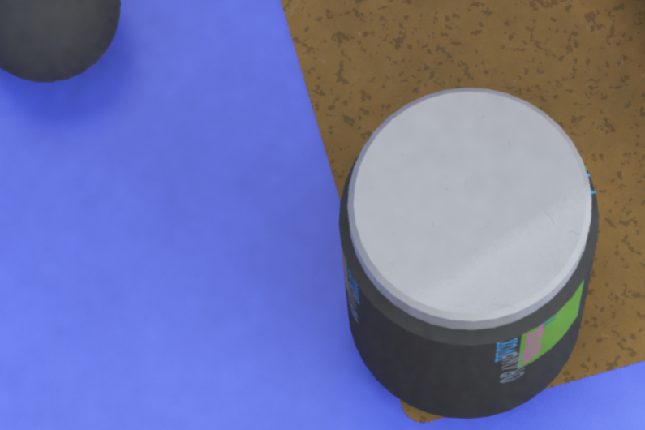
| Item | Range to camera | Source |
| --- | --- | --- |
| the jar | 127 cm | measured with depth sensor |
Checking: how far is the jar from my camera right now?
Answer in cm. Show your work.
Depth ≈ 127.0 cm (given)
No estimate is needed, so the answer is 127.0 cm.
